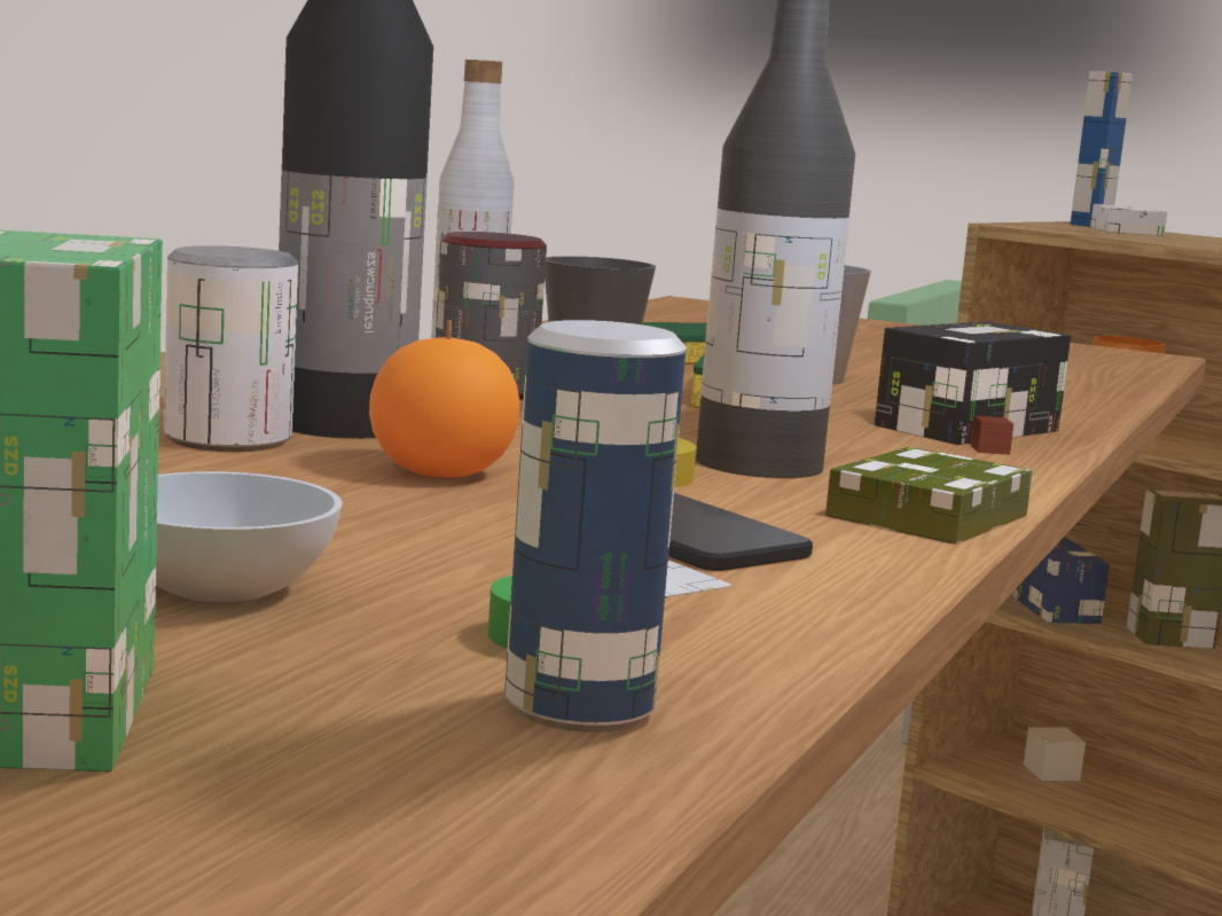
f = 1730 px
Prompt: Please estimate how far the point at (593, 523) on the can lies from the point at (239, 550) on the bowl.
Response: Straight line: 170 millimetres.

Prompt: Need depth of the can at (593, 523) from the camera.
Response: Looks like 565 millimetres.

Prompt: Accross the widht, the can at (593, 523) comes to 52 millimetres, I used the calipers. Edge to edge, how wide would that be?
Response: 52 millimetres

